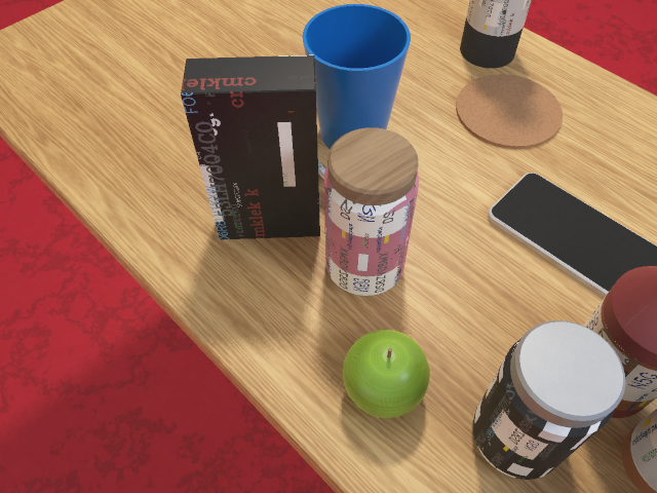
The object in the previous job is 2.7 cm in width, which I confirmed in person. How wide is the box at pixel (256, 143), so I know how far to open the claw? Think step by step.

Distance from the camera ≈ 42.3 cm
Opposite edges: (195, 149), (317, 145)
Apparent size = √((317 - 195)² + (149 - 145)²) = 122 px
Focal length ≈ 600 px
Real size = distance from the camera × apparent size / focal length = 42.3 × 122 / 600 = 8.6 cm
